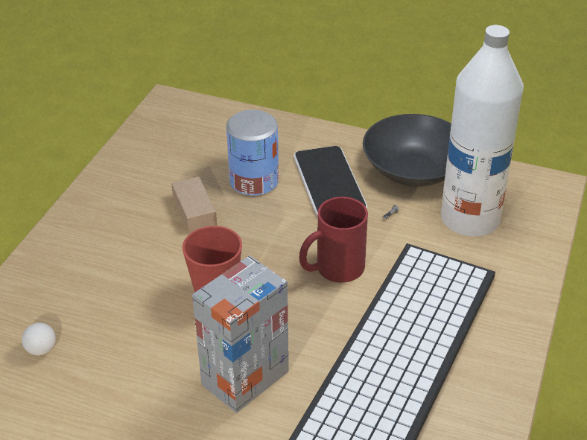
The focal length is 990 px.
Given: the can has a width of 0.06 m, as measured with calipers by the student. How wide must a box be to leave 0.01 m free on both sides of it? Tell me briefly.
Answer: Going by the figure you gave, it's 0.08 m.
